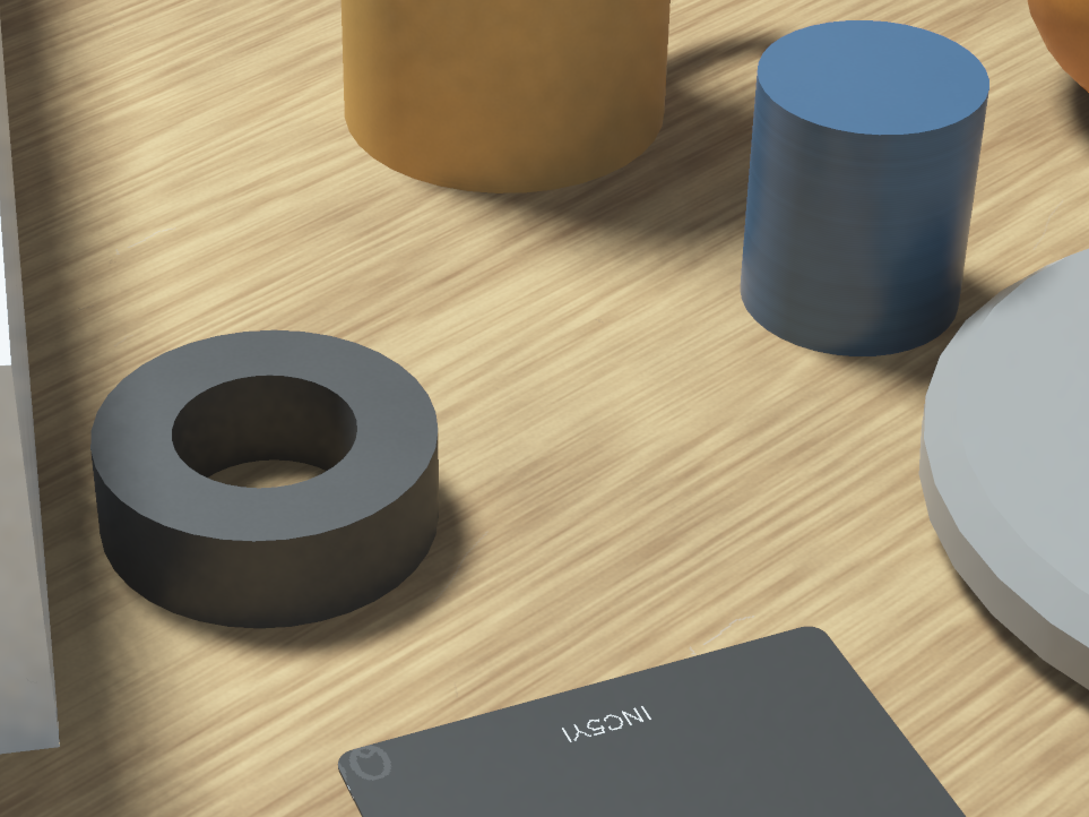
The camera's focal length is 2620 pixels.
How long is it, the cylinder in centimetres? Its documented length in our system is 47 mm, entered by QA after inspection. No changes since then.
4.7 cm
